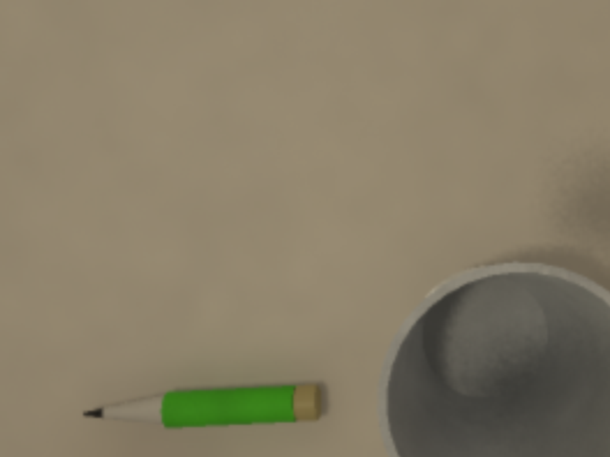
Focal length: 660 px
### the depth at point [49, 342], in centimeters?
32 centimeters

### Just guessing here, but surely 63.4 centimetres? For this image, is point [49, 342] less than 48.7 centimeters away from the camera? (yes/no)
yes

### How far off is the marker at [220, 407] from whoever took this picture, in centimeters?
29.3 centimeters

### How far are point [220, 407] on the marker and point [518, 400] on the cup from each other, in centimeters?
13 centimeters

